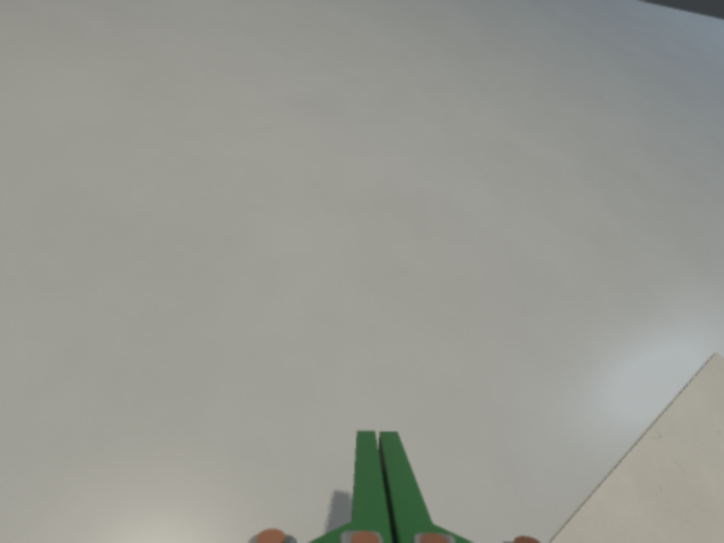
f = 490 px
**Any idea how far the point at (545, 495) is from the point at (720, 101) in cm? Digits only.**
62.1

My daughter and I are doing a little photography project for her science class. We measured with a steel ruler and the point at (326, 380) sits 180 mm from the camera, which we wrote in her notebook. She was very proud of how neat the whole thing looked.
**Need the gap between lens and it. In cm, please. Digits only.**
18

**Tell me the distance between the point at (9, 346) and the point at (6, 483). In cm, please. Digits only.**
4.4

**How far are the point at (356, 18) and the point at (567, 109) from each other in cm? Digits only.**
20

